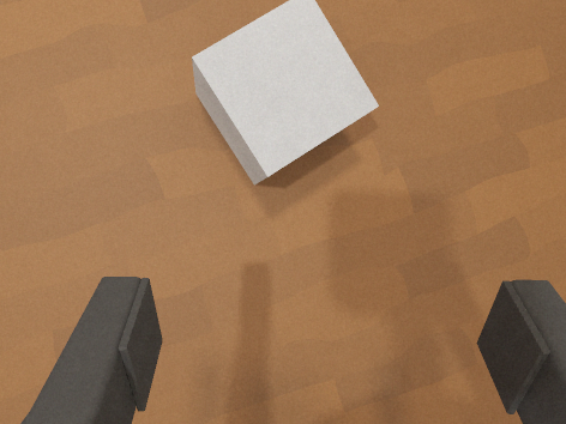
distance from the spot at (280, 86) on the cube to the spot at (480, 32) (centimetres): 15
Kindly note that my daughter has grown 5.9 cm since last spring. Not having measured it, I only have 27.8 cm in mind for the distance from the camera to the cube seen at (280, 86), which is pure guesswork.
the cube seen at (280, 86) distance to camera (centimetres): 19
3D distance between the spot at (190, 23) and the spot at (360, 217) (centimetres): 14
